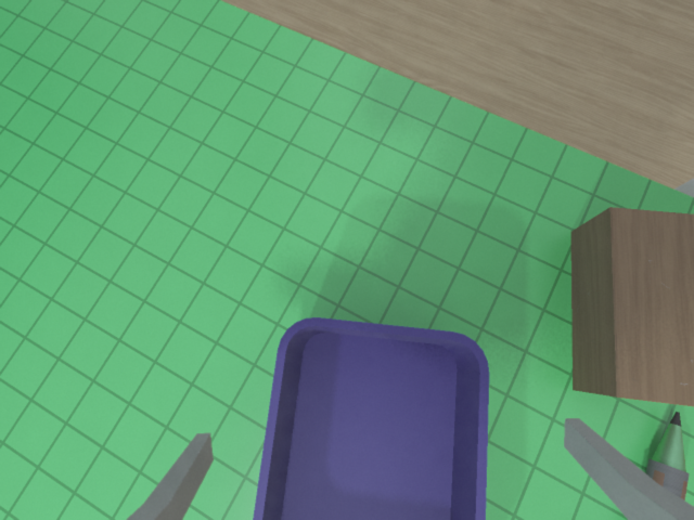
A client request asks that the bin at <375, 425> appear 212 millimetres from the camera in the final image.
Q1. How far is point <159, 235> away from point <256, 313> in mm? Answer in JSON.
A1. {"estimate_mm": 88}

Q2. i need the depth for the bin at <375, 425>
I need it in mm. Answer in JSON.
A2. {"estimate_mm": 238}

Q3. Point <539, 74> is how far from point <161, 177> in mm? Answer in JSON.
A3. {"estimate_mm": 1316}

